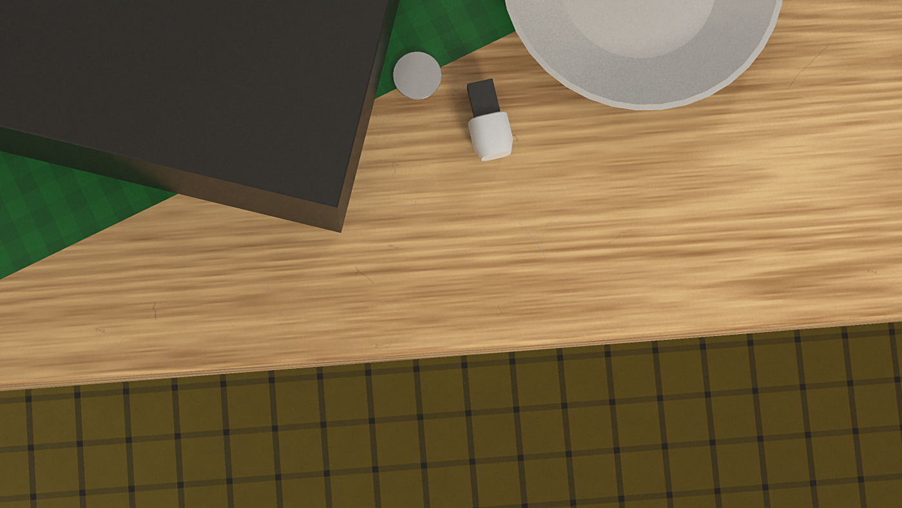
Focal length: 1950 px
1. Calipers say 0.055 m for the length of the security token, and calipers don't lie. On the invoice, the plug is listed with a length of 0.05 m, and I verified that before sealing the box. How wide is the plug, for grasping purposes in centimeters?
~2.5 centimetres
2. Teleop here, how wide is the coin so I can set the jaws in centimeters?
~3 centimetres
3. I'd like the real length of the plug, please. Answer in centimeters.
5 centimetres
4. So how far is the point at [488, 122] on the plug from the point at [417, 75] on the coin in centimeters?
~6 centimetres
